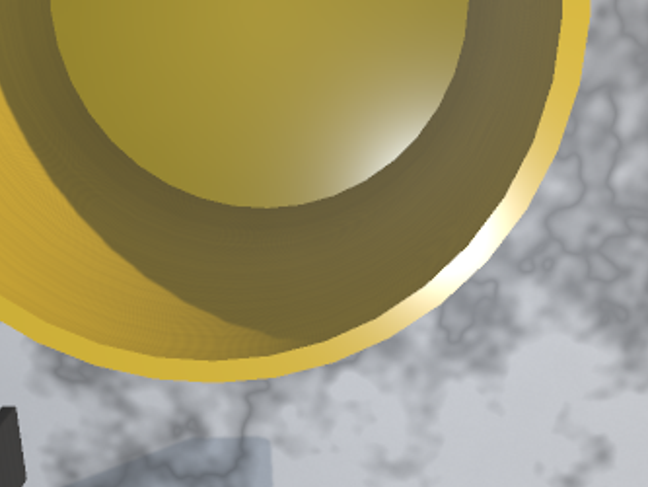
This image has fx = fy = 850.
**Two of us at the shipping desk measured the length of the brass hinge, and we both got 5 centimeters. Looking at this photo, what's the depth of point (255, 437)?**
19.7 centimeters.

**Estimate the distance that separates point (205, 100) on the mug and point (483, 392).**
8.9 centimeters.

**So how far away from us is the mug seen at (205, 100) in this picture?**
17.1 centimeters.

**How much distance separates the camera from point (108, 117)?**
17.2 centimeters.

